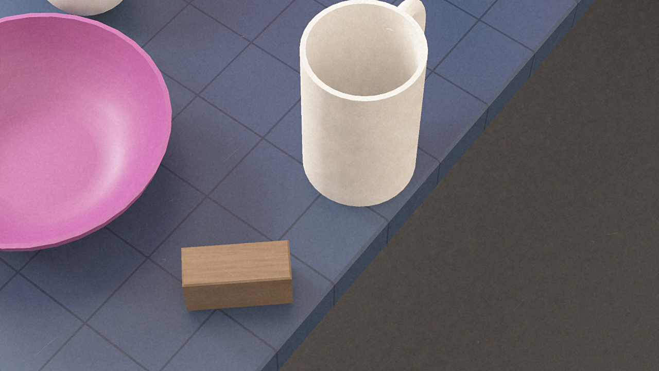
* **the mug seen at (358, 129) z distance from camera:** 71 centimeters.
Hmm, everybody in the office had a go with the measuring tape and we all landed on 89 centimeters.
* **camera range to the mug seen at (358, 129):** 89 centimeters.
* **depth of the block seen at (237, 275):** 90 centimeters.
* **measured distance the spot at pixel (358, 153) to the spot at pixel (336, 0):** 21 centimeters.
